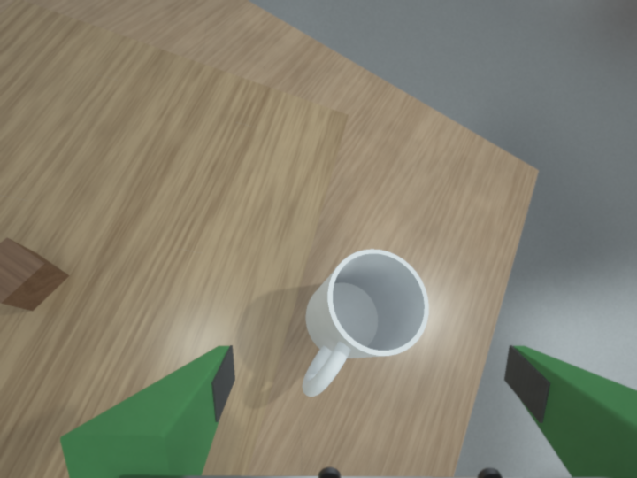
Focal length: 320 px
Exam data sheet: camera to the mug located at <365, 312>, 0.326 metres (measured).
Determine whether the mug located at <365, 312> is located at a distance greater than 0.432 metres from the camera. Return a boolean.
False

